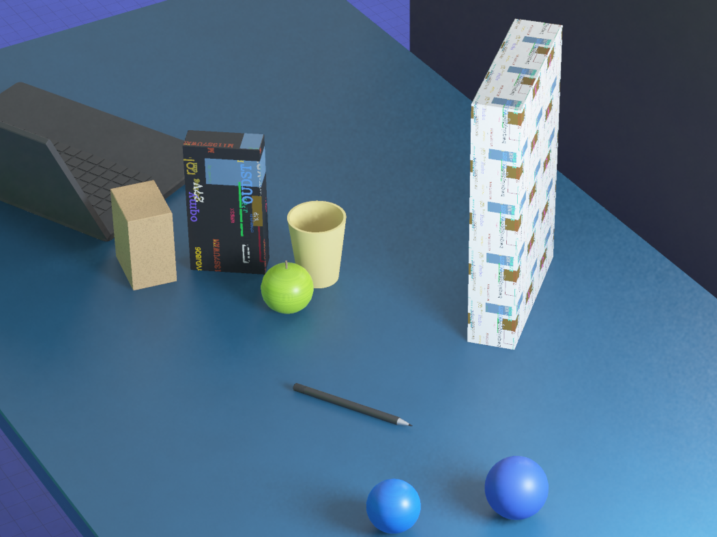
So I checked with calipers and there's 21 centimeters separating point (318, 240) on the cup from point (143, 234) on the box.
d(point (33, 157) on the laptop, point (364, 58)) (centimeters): 65
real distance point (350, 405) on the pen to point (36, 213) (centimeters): 57
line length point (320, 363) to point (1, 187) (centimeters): 52
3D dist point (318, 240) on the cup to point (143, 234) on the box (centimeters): 21
